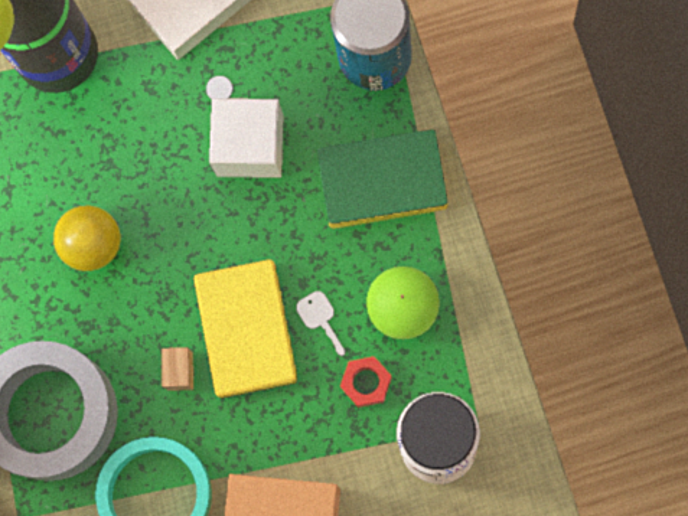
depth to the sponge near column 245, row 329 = 164 centimeters
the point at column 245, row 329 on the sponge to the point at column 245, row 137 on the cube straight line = 17 centimeters
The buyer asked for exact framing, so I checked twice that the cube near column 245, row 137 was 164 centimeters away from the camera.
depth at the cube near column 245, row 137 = 164 centimeters
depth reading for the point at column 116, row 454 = 163 centimeters
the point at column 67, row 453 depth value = 161 centimeters
